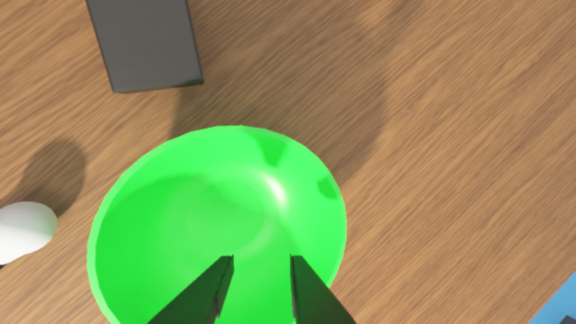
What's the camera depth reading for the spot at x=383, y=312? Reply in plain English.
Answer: The spot at x=383, y=312 sits 0.263 m from the camera.
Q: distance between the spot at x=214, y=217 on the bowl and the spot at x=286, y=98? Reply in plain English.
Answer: From the spot at x=214, y=217 on the bowl to the spot at x=286, y=98 it is 0.096 m.
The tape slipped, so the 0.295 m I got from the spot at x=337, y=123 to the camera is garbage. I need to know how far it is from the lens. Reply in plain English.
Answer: Measured from the camera, the spot at x=337, y=123 is 0.203 m away.
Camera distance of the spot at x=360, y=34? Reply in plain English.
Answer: The distance from the camera to the spot at x=360, y=34 is 0.194 m.
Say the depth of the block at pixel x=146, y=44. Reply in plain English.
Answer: The block at pixel x=146, y=44 is at a depth of 0.128 m.
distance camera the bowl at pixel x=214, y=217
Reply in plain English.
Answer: The distance between the lens and the bowl at pixel x=214, y=217 is 0.184 m.
